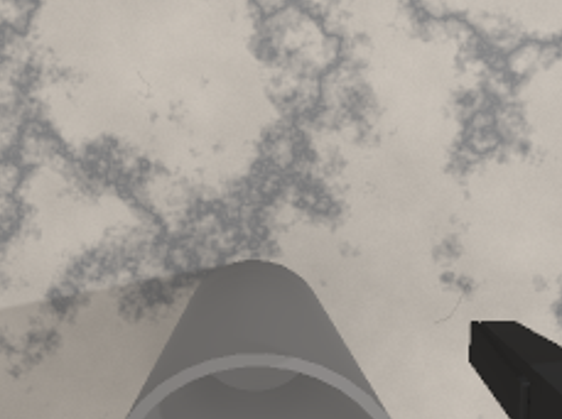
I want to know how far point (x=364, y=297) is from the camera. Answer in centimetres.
about 29.7 centimeters

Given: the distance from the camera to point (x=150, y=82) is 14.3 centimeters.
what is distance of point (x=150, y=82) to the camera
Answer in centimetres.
14.3 centimeters

